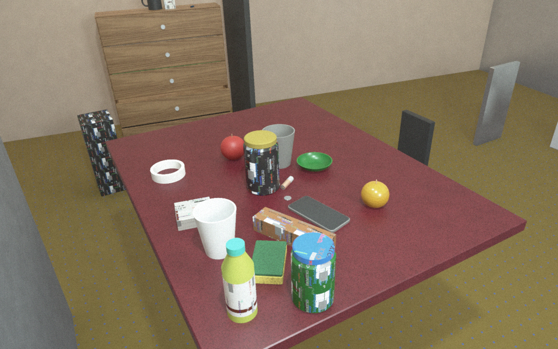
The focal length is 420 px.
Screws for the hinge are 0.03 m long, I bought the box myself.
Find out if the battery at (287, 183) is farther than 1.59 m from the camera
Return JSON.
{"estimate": false}
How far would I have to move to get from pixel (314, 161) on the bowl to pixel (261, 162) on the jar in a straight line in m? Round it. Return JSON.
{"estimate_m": 0.24}
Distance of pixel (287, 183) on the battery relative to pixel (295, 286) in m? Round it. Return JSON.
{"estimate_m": 0.41}
